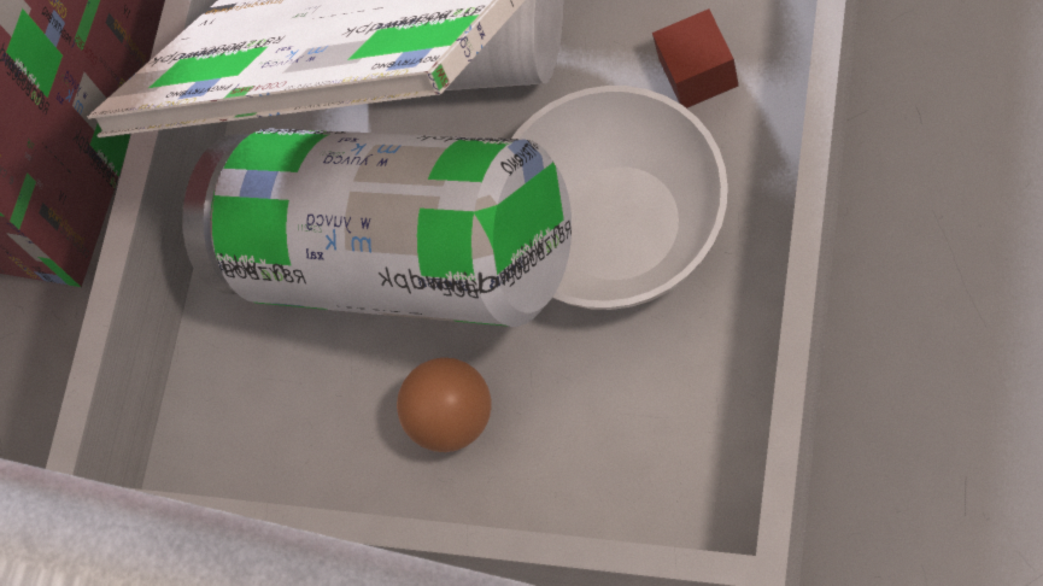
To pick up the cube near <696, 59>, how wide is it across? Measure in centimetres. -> 3cm
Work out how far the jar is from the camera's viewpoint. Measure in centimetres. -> 80.9cm
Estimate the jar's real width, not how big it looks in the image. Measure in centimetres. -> 7.4cm
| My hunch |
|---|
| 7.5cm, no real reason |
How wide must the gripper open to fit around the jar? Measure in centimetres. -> 7.4cm
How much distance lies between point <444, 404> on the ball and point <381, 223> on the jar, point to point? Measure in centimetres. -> 8.7cm
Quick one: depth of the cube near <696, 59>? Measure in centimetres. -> 90.5cm
